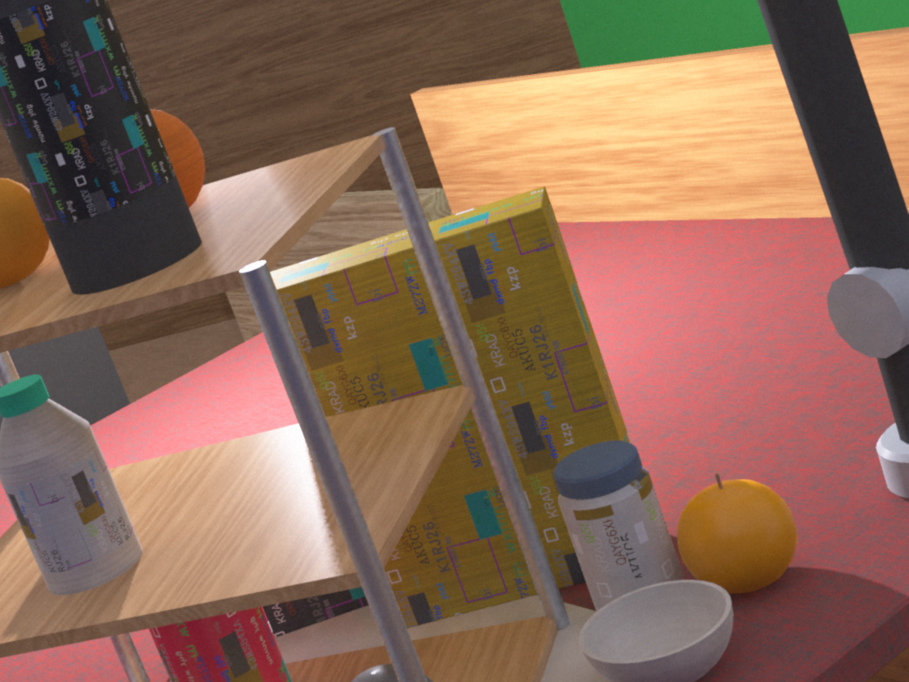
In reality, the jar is 60 mm wide.
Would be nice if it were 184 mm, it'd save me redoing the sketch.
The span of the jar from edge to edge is 60 mm.
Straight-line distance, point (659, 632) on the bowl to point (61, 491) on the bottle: 380 mm.
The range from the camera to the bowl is 1133 mm.
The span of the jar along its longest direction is 97 mm.
